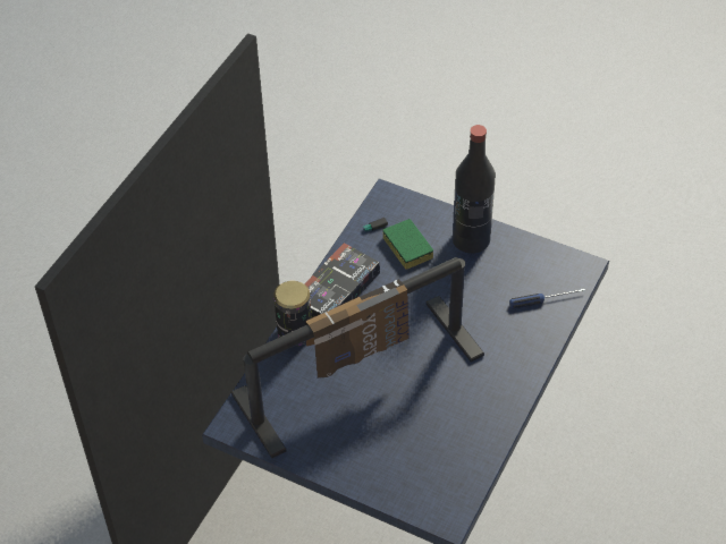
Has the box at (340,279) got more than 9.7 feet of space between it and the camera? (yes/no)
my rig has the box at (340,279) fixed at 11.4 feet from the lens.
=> Yes.
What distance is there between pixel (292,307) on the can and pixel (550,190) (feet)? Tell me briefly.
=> 7.4 feet
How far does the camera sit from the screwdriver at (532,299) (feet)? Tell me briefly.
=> The depth is 11.3 feet.
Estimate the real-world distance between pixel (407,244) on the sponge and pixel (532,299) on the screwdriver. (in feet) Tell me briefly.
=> It comes to 1.1 feet.
